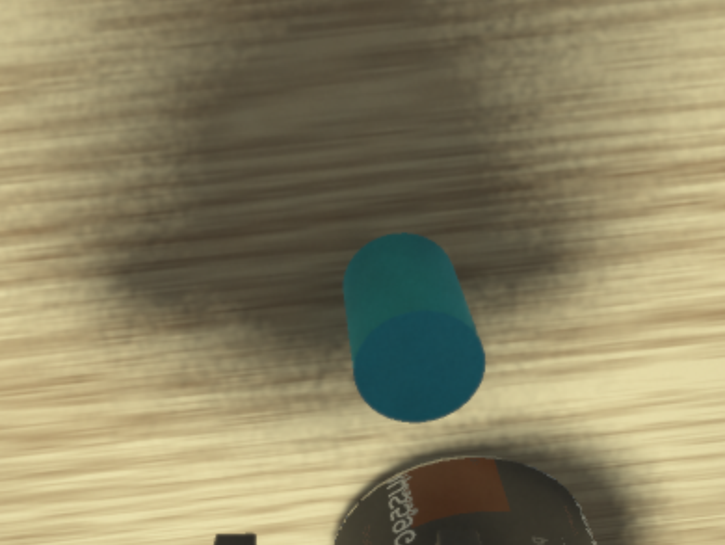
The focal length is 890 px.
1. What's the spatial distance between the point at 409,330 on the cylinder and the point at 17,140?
Somewhere around 9.4 cm.
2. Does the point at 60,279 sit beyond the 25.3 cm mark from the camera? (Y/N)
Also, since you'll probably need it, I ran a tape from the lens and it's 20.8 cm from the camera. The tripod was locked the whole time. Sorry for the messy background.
N
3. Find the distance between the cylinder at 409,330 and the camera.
17.8 cm.
